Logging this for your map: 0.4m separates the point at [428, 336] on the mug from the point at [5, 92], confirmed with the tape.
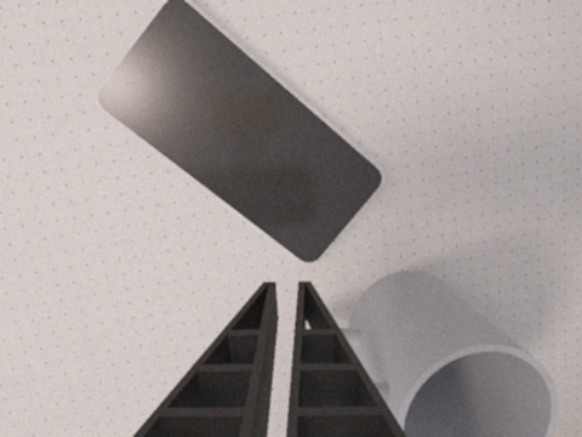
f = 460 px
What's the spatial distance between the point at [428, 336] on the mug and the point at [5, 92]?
0.4m
